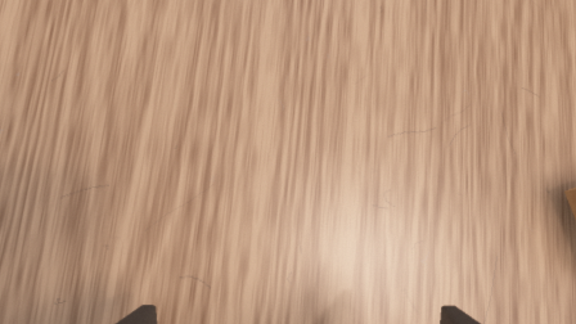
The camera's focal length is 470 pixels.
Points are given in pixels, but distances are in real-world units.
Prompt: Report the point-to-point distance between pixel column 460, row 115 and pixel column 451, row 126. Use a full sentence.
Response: As the crow flies, pixel column 460, row 115 to pixel column 451, row 126 is 0.5 centimetres.

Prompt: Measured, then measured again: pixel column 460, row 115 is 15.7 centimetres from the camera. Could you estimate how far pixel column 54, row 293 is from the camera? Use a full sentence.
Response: The camera sees pixel column 54, row 293 at a depth of 13.1 centimetres.

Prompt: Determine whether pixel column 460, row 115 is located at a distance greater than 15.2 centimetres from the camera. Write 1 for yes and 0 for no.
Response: 1

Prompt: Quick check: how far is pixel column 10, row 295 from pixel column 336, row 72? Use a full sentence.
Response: Measured point to point, pixel column 10, row 295 and pixel column 336, row 72 are 11.5 centimetres apart.

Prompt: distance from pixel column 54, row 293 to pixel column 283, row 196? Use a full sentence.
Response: As the crow flies, pixel column 54, row 293 to pixel column 283, row 196 is 6.9 centimetres.

